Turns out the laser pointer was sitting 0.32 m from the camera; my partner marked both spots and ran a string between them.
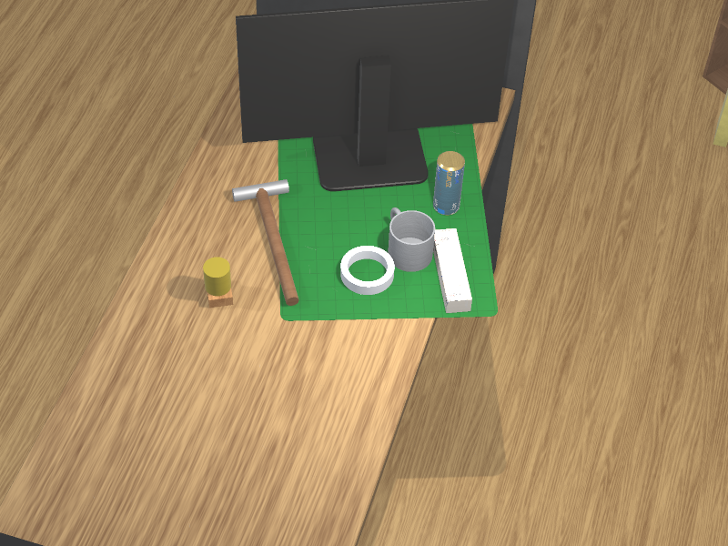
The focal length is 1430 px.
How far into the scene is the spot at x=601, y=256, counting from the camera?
3.62 m

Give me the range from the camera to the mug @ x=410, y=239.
2.78 m

